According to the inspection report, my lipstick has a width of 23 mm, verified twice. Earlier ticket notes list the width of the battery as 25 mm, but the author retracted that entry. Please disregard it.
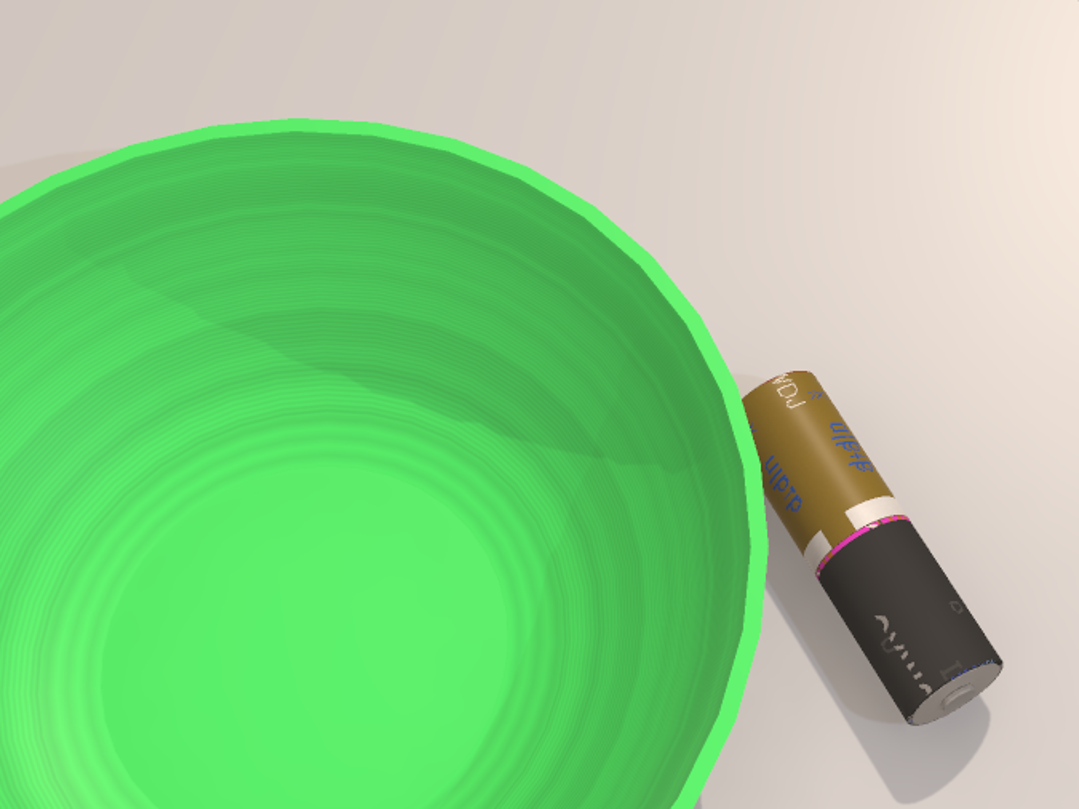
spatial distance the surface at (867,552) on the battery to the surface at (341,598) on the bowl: 103 mm.
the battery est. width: 20 mm.
